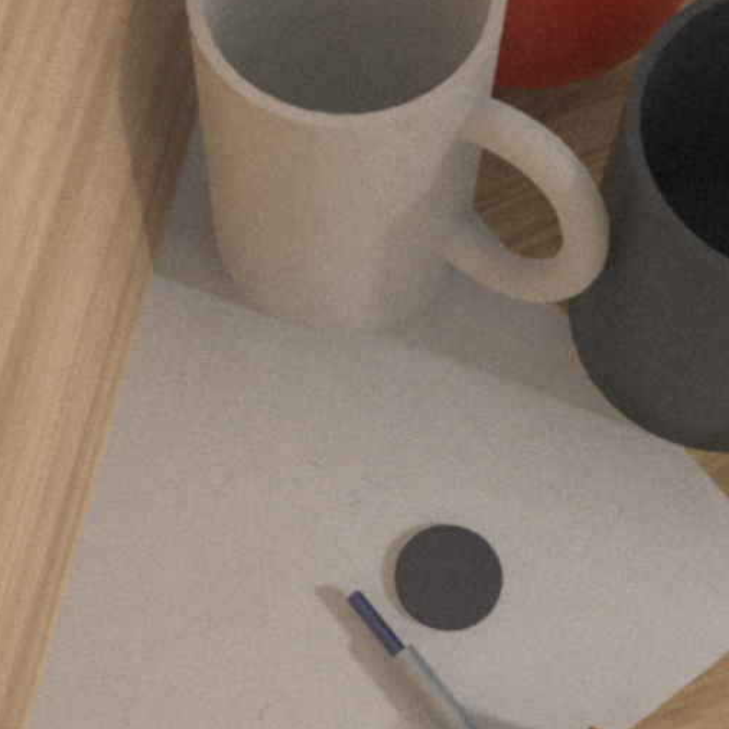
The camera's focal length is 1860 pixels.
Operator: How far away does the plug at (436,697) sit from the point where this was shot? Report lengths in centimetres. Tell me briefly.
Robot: Somewhere near 42.8 centimeters.
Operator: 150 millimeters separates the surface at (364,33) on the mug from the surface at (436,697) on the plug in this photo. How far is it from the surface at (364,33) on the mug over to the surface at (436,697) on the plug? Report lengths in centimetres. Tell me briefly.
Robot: 15 centimeters, going by the figure you gave.
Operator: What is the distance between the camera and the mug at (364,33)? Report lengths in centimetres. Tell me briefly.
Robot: It's 42.6 centimeters away.
